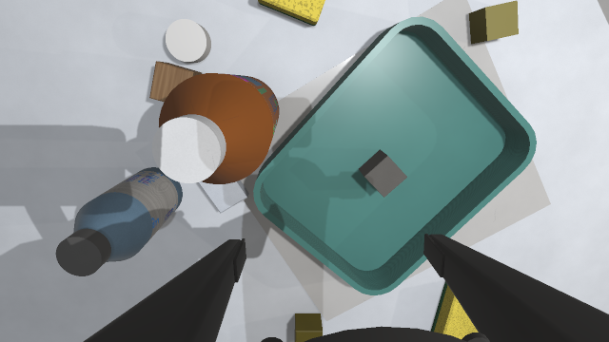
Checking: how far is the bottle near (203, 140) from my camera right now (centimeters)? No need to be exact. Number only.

15

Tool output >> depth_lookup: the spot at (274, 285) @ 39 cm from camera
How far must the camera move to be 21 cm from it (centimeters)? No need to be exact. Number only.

18

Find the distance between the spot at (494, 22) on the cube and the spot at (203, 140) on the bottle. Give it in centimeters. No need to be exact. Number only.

28

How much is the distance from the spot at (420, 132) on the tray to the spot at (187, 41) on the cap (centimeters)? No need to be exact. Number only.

24

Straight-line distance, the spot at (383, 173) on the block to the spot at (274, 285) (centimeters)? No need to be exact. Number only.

18

